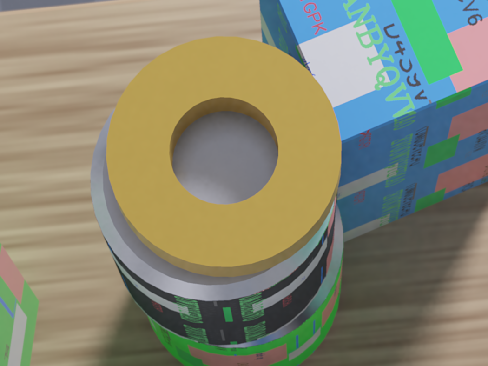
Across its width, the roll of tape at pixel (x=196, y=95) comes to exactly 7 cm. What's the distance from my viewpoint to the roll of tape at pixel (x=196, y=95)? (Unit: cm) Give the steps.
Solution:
Actual size = 7.0 cm (from the question)
Edges: (106, 156), (340, 156)
Size in pixels = 340 - 106 = 234 px
Focal length ≈ 2750 px
Distance = focal length * actual size / size in pixels = 2750 * 7.0 / 234 = 82.3 cm
